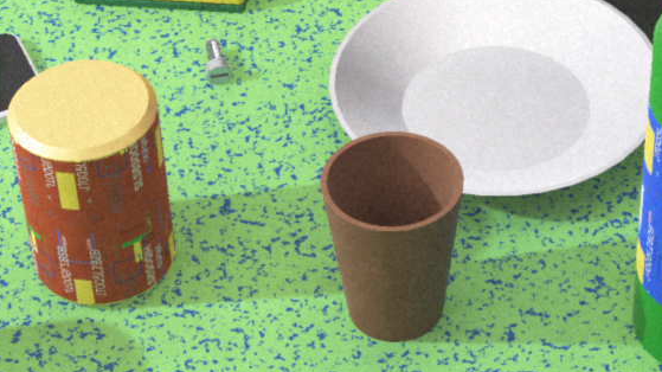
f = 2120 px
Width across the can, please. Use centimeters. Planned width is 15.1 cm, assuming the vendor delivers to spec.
7.3 centimetres
